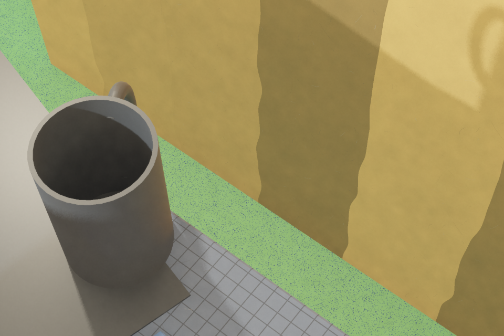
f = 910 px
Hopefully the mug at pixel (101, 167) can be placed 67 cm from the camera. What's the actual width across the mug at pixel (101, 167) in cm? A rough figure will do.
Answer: about 7 cm
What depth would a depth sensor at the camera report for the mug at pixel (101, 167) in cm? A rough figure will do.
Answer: about 59 cm
